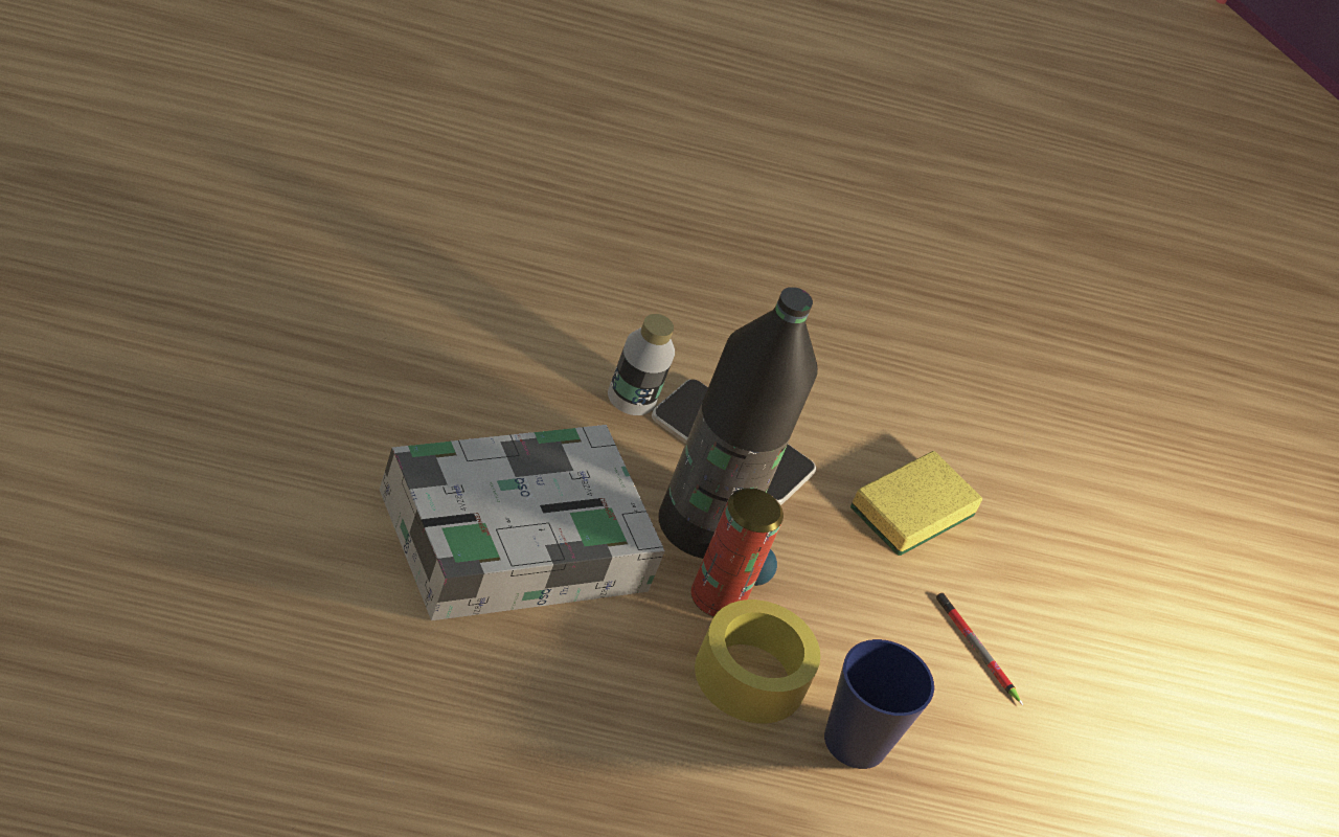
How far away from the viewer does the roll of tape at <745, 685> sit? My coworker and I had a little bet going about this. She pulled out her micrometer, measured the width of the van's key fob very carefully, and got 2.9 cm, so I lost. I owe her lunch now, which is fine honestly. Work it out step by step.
True size ≈ 10.4 cm
Opposite edges: (705, 636), (809, 686)
Apparent size = √((809 - 705)² + (686 - 636)²) = 115 px
Focal length ≈ 3000 px
Depth = focal length · true size / apparent size = 3000 · 10.4 / 115 = 271.3 cm
